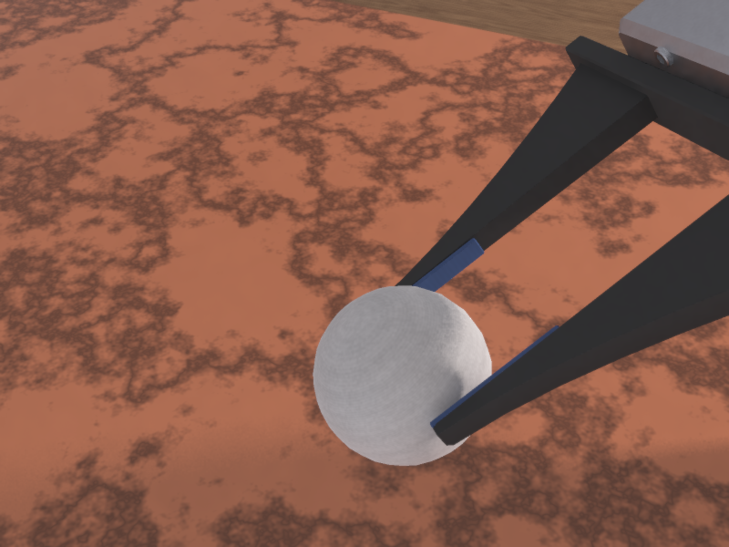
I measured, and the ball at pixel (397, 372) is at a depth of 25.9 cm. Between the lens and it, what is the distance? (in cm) 25.9
